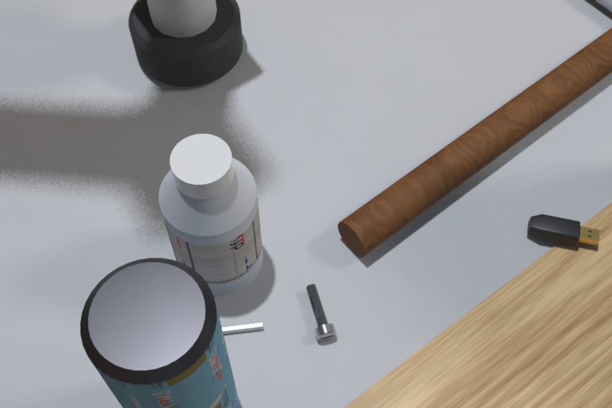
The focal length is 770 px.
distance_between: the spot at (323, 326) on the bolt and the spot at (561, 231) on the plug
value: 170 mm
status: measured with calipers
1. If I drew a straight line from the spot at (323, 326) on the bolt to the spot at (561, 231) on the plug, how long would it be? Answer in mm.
From what you told me, 170 mm.
